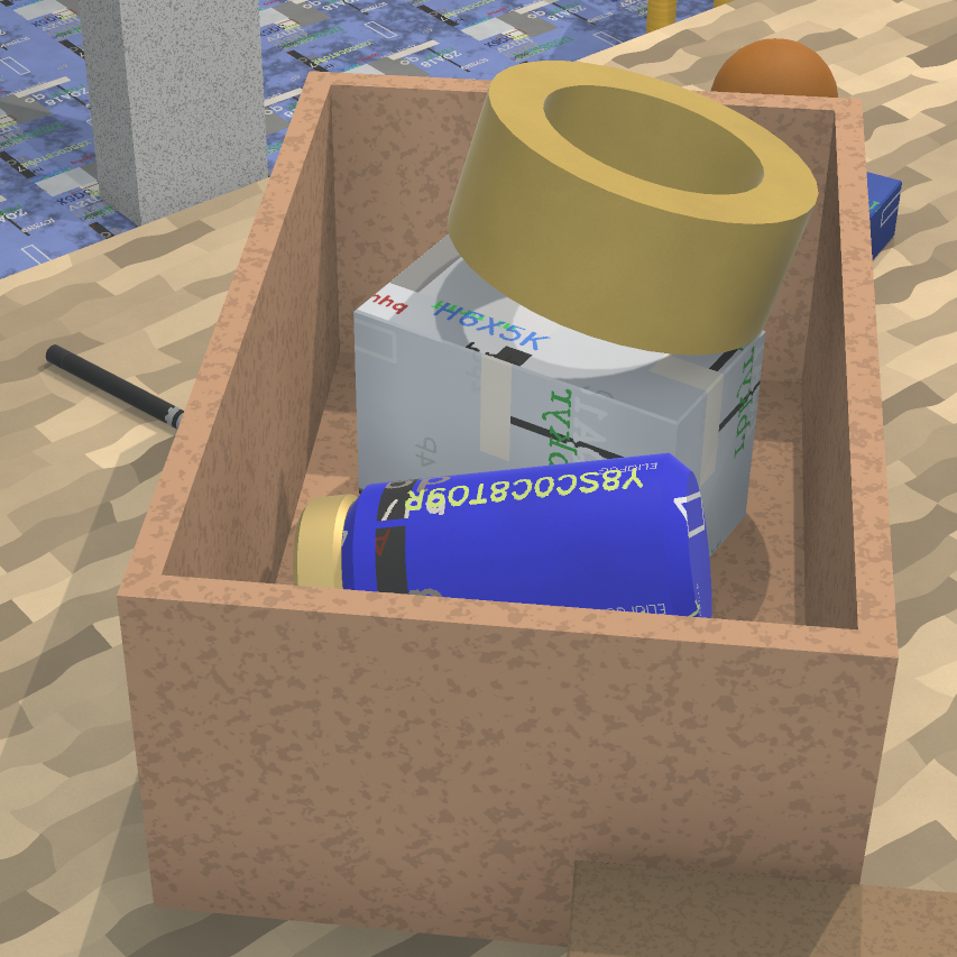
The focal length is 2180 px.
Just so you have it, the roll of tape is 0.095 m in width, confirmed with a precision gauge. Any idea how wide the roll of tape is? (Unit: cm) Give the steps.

True size = 9.5 cm (from the question)
No estimate is needed, so the answer is 9.5 cm.
